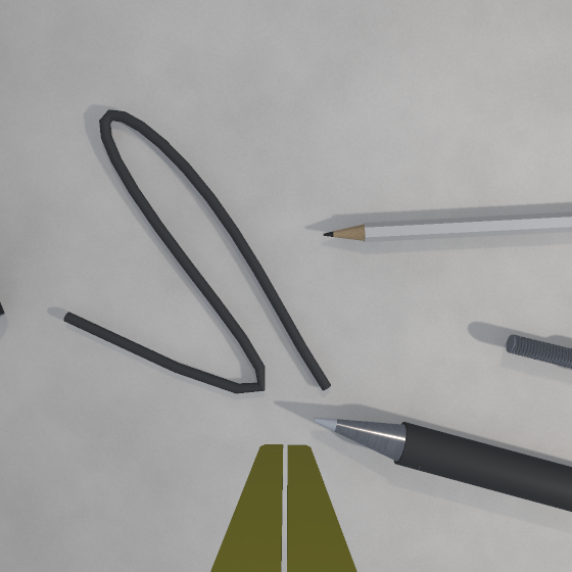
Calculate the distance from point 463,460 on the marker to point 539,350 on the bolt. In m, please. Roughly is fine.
approximately 0.05 m
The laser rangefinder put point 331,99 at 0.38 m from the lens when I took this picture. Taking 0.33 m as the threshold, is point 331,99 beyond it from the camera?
yes
